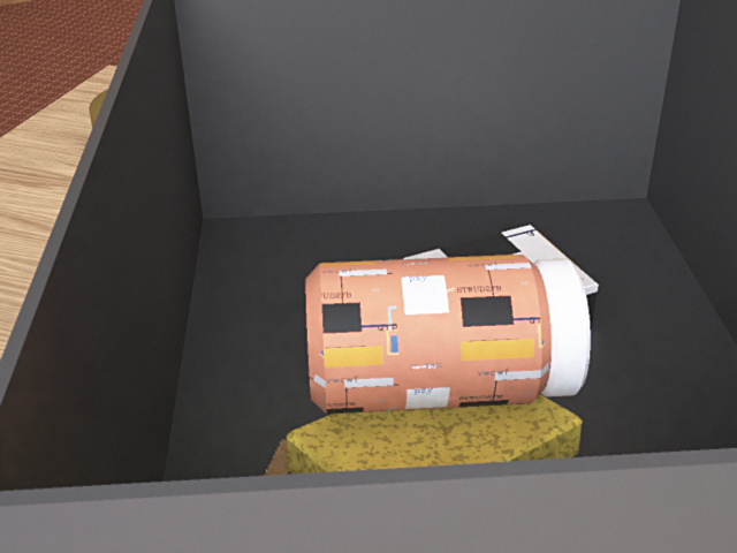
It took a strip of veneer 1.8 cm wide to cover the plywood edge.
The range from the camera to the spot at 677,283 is 54.9 cm.
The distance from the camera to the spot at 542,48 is 56.7 cm.
